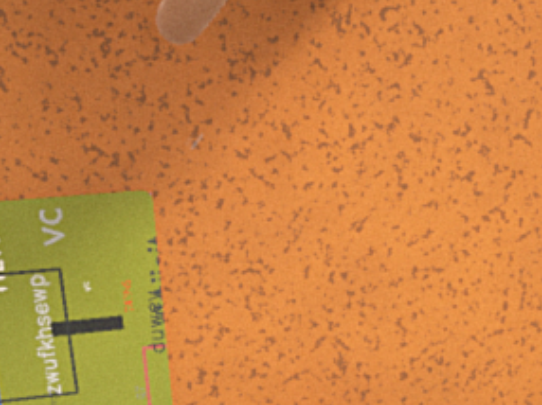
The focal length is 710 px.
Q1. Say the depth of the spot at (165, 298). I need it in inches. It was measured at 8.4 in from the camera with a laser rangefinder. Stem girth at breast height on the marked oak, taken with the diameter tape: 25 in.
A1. 8.4 in.

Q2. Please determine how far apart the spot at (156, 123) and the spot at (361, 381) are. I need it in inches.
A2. 4.2 in.

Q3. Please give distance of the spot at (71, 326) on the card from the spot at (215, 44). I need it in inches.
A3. 3.6 in.

